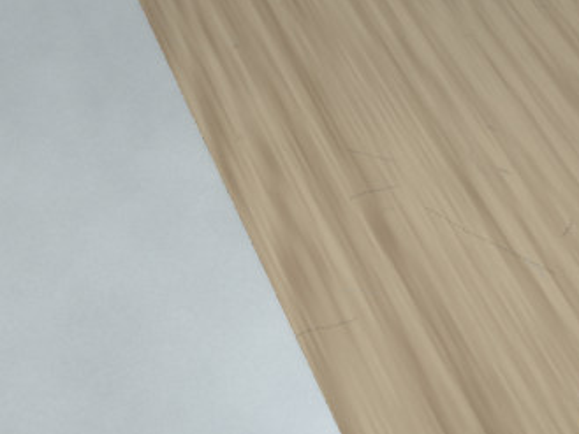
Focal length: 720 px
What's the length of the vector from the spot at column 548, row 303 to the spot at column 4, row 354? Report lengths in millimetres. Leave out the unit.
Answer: 124
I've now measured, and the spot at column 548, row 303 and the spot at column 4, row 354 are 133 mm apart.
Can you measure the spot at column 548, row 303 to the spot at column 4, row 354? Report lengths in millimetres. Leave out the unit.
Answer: 133
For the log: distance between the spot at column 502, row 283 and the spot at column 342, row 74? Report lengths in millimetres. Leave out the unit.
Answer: 75
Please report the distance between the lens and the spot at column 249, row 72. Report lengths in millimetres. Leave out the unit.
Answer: 208
